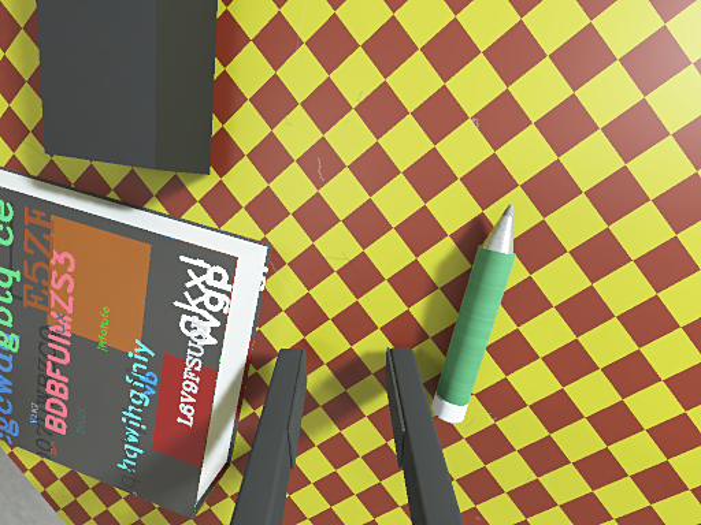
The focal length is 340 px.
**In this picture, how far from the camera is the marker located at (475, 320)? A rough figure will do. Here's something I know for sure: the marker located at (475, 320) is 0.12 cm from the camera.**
I think there's been a mix-up: it looks like 0.12 metres, not 0.12 cm.

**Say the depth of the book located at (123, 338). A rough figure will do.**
Around 0.13 metres.

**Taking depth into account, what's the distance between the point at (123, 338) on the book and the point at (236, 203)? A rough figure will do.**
They're about 0.07 metres apart.

